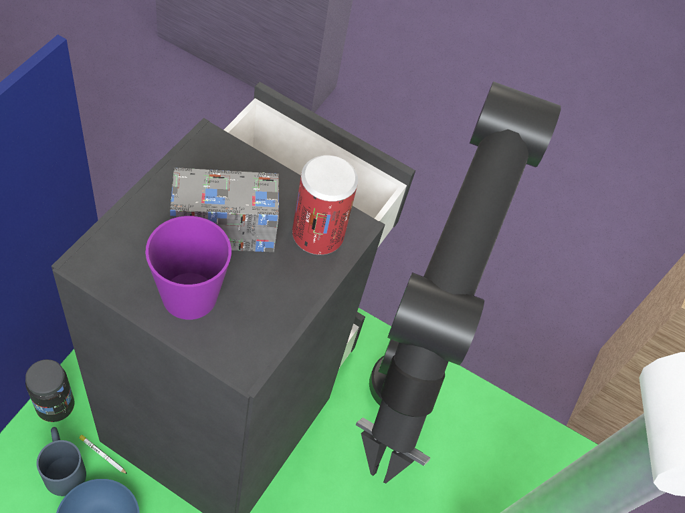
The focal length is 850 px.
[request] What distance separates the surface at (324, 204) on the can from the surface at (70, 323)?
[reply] Roughly 386 millimeters.
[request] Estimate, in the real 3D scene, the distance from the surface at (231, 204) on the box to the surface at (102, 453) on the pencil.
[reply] Around 674 millimeters.
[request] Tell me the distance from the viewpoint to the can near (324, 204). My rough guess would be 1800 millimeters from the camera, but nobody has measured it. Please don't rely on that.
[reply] The depth is 970 millimeters.
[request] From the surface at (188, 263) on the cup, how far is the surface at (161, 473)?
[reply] roughly 534 millimeters
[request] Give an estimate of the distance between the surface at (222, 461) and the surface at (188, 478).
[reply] I get 185 millimeters.
